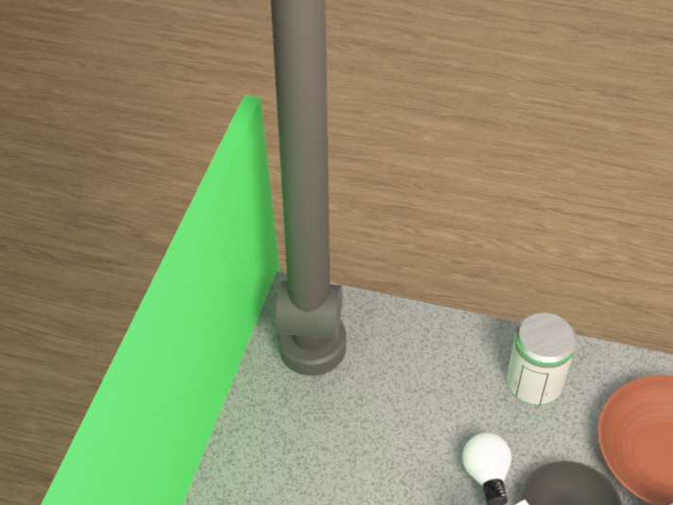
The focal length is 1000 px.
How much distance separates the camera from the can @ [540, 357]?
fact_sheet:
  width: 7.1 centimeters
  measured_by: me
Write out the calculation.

Physical size ~ 7.1 cm (your figure)
Endpoints: (511, 351), (569, 365)
Apparent size = sqrt((569 - 511)**2 + (365 - 351)**2) = 60 px
Depth = focal length * physical size / apparent size = 1000 * 7.1 / 60 = 118.3 cm
